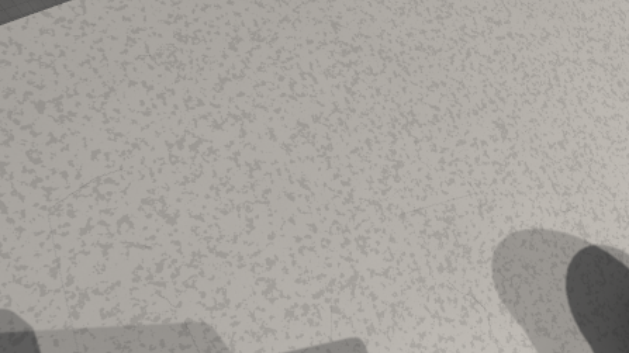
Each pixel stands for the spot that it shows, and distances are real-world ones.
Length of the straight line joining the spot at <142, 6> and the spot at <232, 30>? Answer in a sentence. Measured point to point, the spot at <142, 6> and the spot at <232, 30> are 2.9 cm apart.
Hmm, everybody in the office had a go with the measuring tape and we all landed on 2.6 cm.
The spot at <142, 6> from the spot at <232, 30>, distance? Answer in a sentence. As the crow flies, the spot at <142, 6> to the spot at <232, 30> is 2.6 cm.
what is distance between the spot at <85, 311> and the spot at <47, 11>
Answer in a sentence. Measured point to point, the spot at <85, 311> and the spot at <47, 11> are 8.1 cm apart.
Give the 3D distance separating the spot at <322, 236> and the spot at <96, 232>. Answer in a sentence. The spot at <322, 236> and the spot at <96, 232> are 5.8 cm apart.
